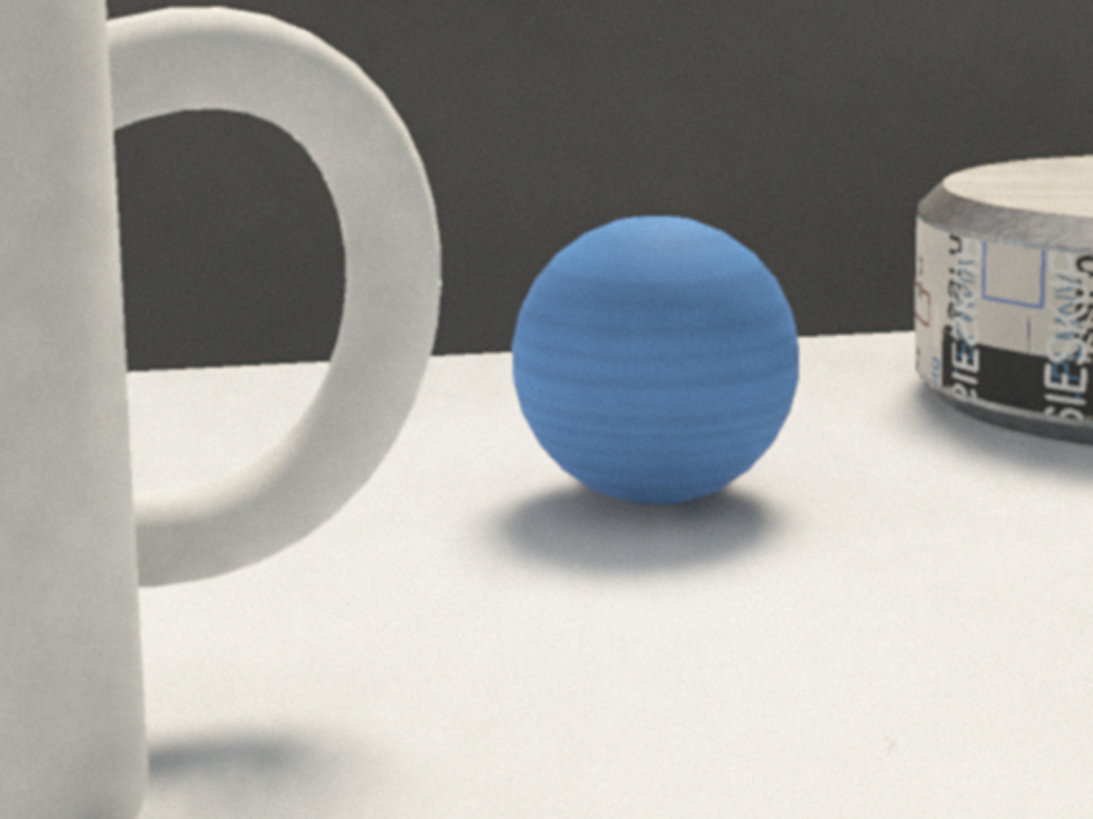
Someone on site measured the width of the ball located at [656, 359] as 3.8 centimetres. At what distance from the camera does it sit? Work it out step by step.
True span ≈ 3.8 cm (as stated)
Edges: (512, 360), (798, 360)
Span in the image = 798 − 512 = 286 px
Focal length ≈ 2190 px
Distance = focal length × true span ÷ span in the image = 2190 × 3.8 ÷ 286 = 29.1 cm
